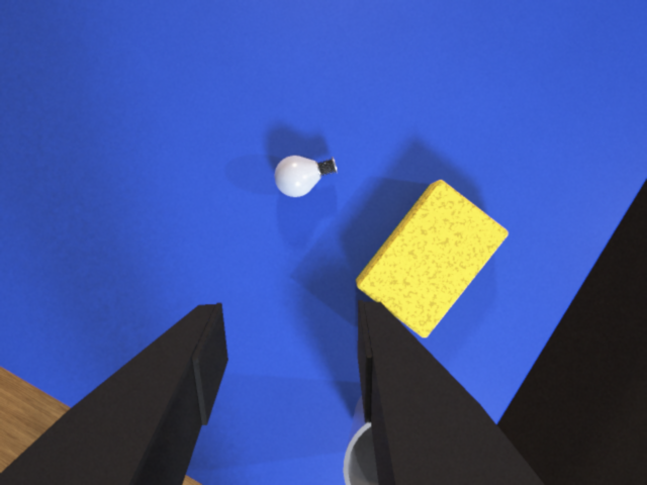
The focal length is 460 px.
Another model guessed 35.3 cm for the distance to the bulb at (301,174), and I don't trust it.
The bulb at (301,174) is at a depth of 33.7 cm.
